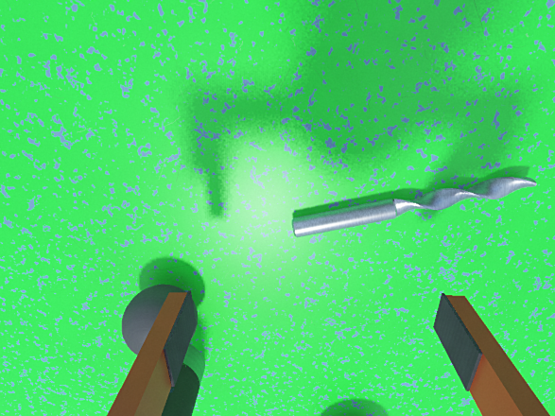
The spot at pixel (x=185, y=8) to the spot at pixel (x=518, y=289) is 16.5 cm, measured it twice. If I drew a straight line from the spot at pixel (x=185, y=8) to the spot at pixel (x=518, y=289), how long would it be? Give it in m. The segment joining the spot at pixel (x=185, y=8) and the spot at pixel (x=518, y=289) has a length of 0.165 m.
